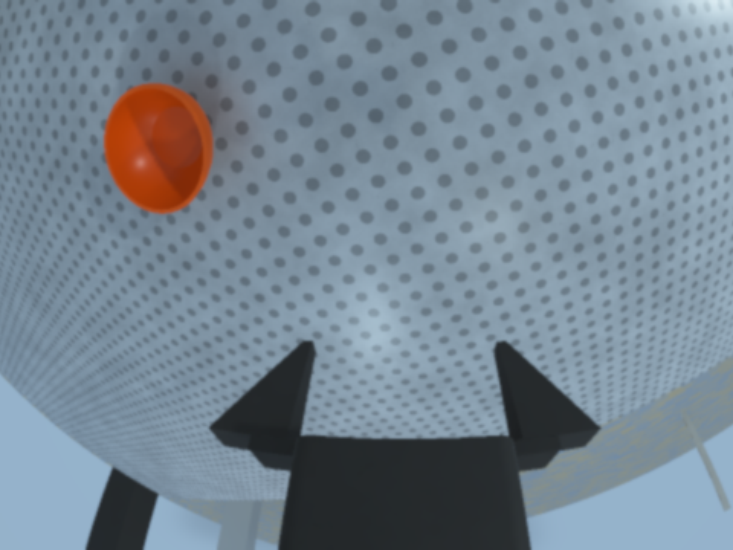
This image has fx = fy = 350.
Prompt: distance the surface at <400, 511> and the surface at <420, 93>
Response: Estimated: 204 mm.

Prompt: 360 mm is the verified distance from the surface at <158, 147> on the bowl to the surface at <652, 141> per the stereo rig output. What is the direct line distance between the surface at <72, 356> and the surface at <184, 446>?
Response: It comes to 245 mm.

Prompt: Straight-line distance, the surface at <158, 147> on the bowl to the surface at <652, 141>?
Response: It's 360 mm, as stated.

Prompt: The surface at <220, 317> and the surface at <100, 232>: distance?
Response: I get 145 mm.

